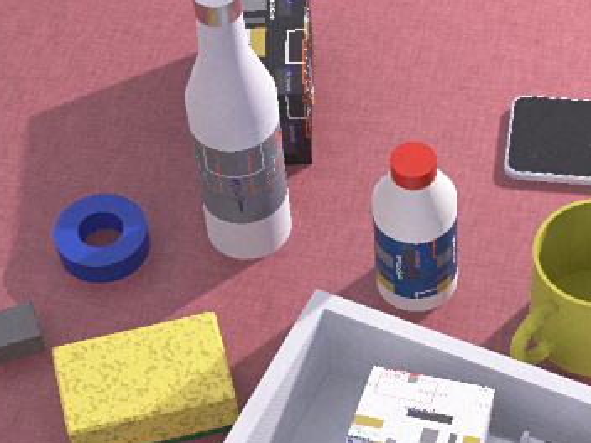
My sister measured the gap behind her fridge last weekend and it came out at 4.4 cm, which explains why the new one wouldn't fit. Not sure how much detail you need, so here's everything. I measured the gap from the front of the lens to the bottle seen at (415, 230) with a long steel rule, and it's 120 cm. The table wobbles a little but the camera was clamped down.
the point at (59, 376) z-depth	121 cm.
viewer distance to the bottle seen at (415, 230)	120 cm.
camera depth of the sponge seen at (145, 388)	120 cm.
